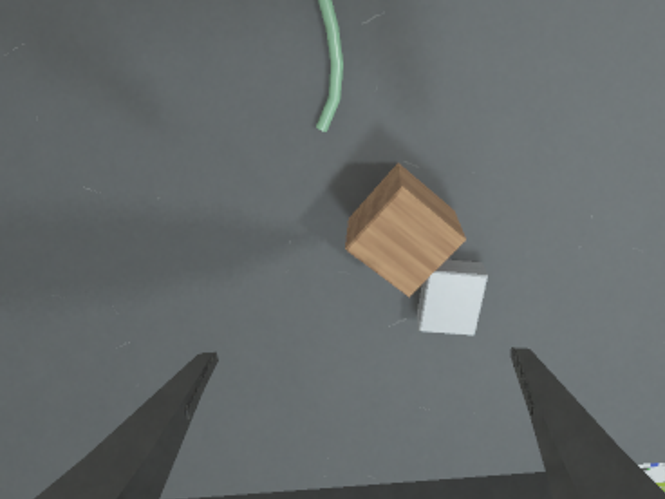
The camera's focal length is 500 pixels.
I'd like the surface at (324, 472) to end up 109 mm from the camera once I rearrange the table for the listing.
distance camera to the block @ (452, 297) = 280 mm.
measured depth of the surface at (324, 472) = 372 mm.
